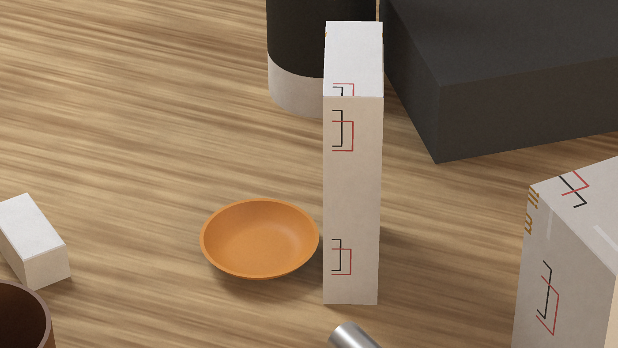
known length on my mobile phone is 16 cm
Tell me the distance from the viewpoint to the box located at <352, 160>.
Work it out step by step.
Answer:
Real span ≈ 19.8 cm
Edge pixels: (353, 21), (353, 304)
Span in pixels = 304 - 21 = 283 px
Focal length ≈ 1480 px
Depth = focal length · real span / span in pixels = 1480 · 19.8 / 283 = 103.5 cm
